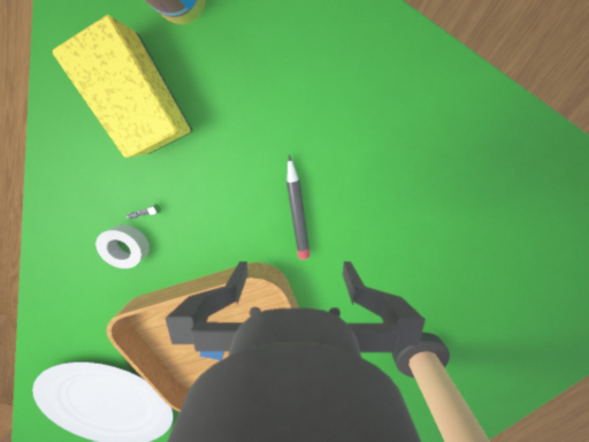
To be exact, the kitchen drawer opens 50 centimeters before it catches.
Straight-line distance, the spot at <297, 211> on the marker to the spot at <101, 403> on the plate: 57.4 centimeters.
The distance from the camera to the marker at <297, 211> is 27.8 centimeters.
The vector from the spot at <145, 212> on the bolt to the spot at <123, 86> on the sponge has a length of 14.3 centimeters.
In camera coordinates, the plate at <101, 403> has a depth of 44.9 centimeters.
